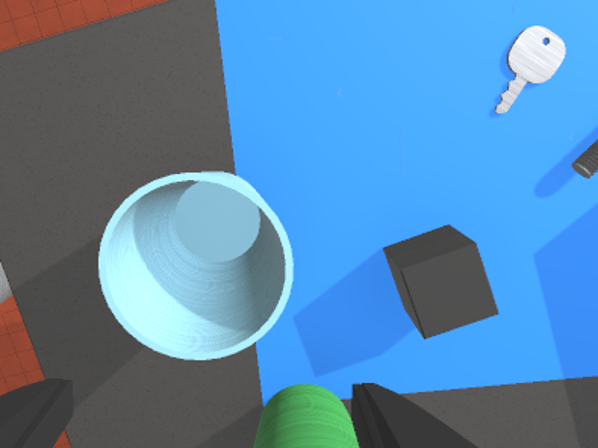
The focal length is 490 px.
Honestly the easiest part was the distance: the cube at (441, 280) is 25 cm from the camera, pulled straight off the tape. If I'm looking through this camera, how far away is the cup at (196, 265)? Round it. 27 cm.
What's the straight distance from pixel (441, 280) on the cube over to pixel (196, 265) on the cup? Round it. 13 cm.
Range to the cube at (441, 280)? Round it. 25 cm.
